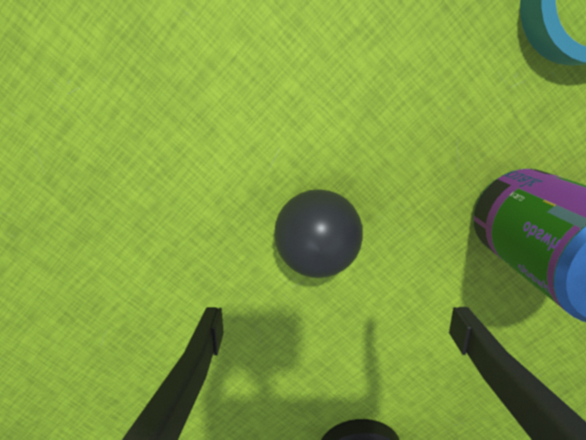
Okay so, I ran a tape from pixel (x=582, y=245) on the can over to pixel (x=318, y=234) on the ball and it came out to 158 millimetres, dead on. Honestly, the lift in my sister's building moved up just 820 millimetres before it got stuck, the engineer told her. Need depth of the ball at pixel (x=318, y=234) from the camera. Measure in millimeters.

265

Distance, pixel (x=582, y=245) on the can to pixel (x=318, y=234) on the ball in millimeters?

158

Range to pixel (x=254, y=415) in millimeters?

409

